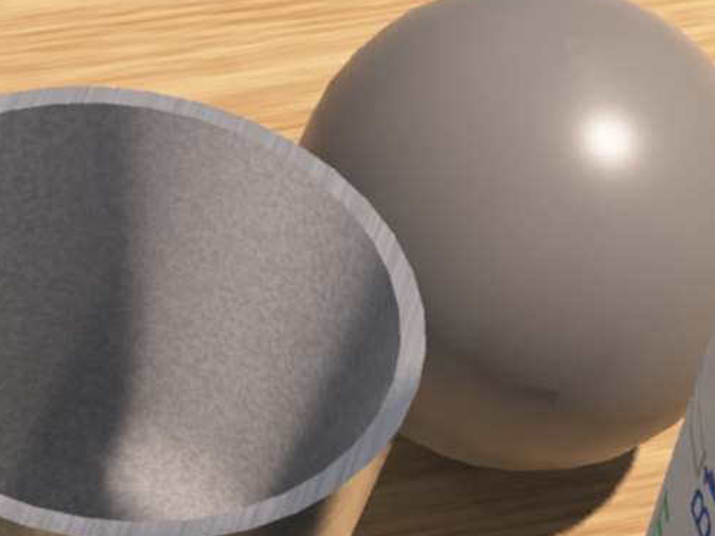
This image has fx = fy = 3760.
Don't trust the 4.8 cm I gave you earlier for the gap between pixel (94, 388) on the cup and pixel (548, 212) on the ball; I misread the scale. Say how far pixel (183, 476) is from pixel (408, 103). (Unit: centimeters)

6.1 cm.

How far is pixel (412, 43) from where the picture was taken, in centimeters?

52.6 cm.

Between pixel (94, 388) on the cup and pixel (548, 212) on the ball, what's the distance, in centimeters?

6.6 cm.

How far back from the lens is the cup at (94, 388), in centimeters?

50 cm.

